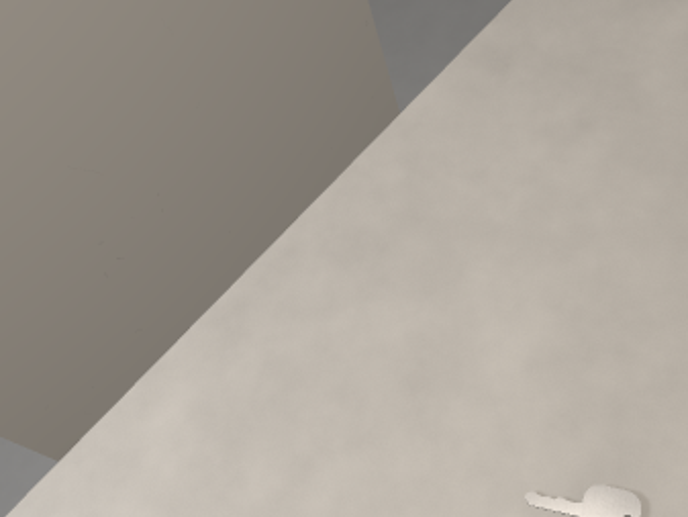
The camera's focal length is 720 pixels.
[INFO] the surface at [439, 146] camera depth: 458 mm
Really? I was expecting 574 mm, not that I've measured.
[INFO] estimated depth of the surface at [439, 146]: 458 mm
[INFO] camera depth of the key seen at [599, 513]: 316 mm
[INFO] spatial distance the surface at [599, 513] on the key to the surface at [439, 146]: 243 mm
